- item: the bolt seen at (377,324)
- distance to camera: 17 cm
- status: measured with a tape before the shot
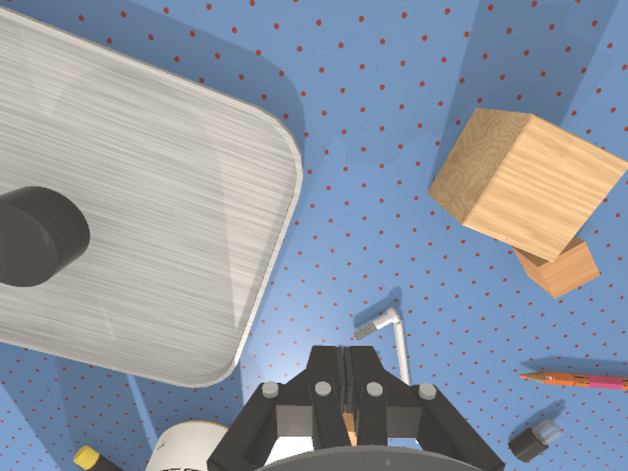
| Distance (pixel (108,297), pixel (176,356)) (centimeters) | 5 |
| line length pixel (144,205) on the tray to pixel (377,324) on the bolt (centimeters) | 13 |
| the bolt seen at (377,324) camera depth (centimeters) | 17 |
